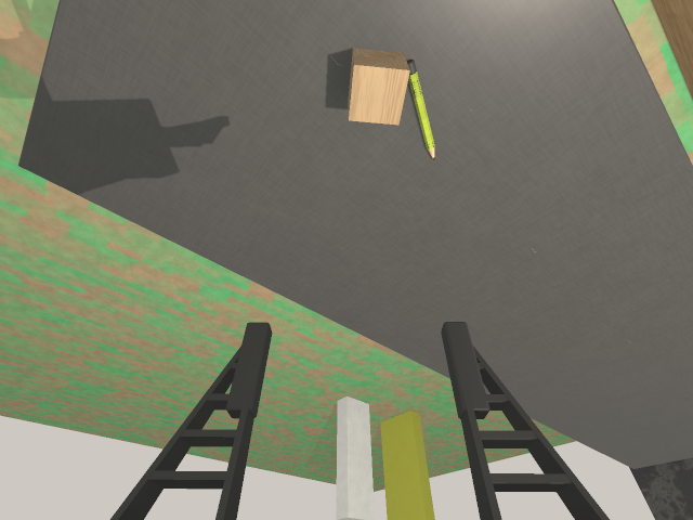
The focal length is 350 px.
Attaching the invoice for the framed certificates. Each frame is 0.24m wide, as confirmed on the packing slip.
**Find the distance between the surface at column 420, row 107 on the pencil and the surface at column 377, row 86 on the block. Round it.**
0.07m

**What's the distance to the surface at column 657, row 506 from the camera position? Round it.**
1.24m

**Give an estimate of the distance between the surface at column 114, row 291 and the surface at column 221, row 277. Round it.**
0.64m

